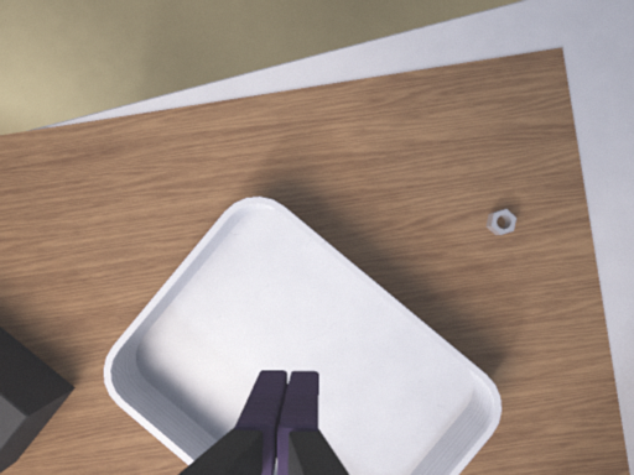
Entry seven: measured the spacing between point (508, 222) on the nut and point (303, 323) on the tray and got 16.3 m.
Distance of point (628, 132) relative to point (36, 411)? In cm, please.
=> 44.7 cm
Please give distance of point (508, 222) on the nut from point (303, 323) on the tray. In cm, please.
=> 16.3 m can't be right. It looks like about 16.3 cm.
